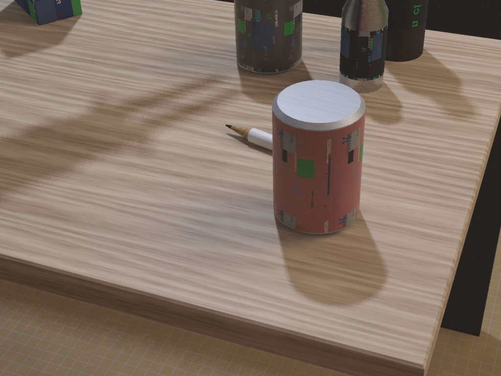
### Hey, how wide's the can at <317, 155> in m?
~0.072 m.

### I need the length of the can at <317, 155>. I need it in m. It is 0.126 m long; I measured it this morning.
0.126 m.

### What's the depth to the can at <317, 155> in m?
~0.647 m.

